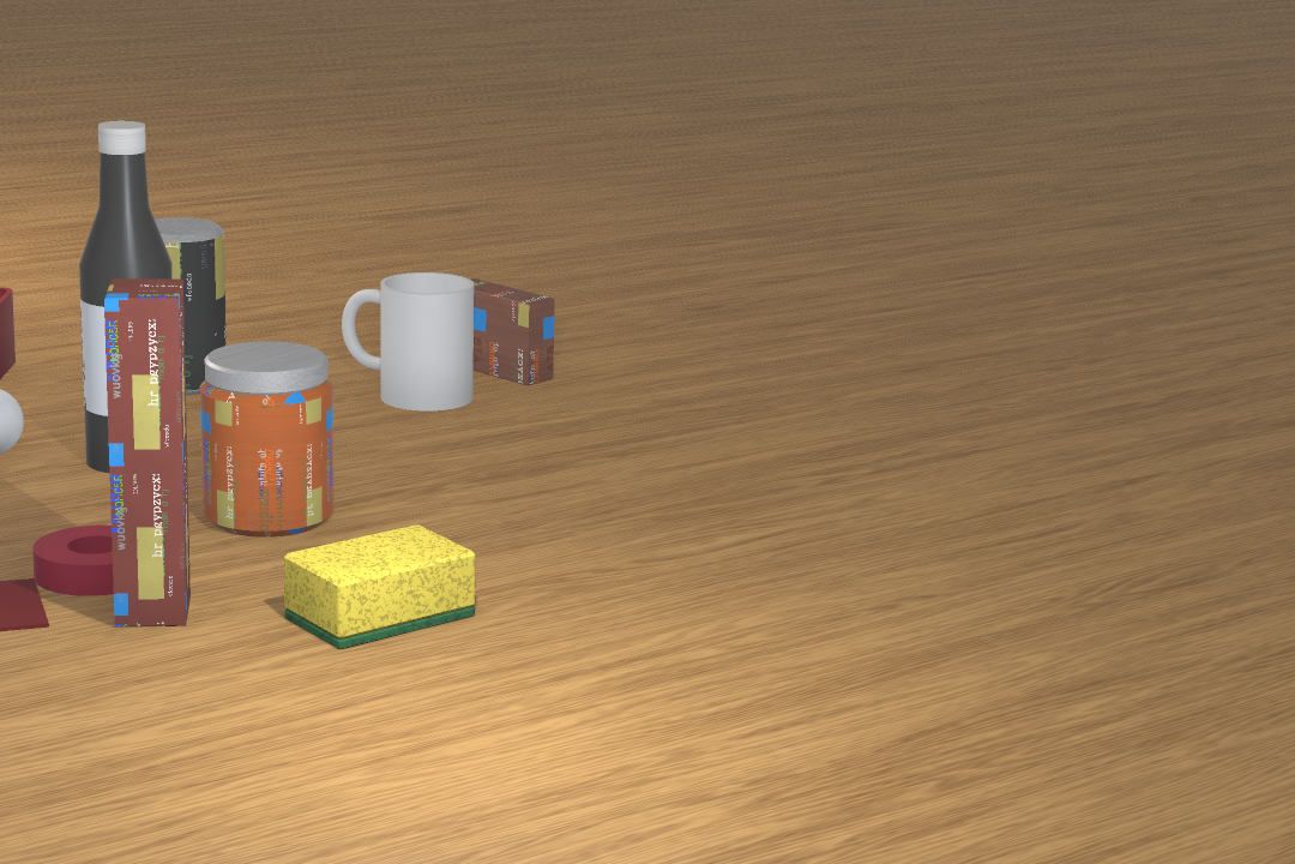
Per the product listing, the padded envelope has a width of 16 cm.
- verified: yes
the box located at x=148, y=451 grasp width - 4 cm
